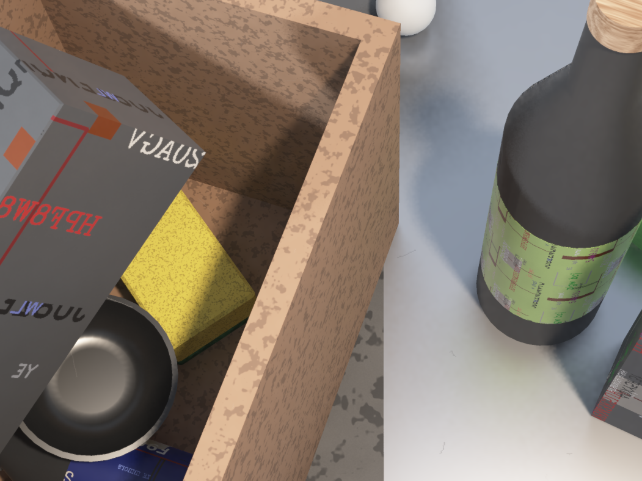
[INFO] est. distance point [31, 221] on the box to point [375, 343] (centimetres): 30
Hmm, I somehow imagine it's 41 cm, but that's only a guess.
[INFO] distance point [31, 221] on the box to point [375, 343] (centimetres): 30
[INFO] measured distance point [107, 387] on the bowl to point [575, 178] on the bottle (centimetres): 28
